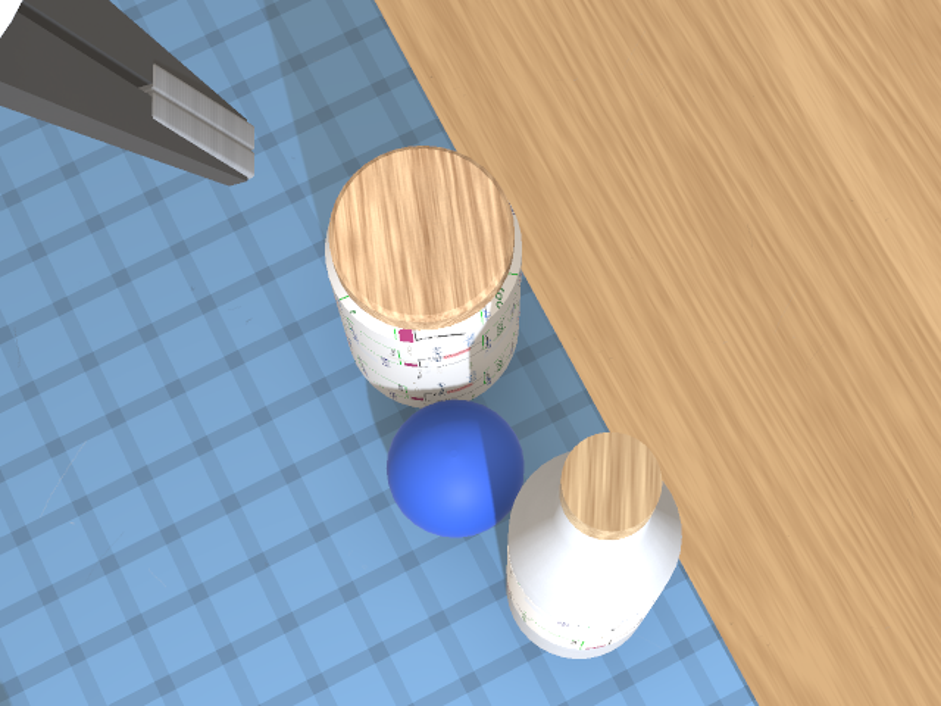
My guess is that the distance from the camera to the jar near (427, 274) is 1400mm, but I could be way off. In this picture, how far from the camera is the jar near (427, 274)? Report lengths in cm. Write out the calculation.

Actual span ≈ 7.1 cm
Endpoints: (330, 276), (519, 276)
Apparent span = 519 − 330 = 189 px
Focal length ≈ 1820 px
Depth = focal length × actual span / apparent span = 1820 × 7.1 / 189 = 68.4 cm
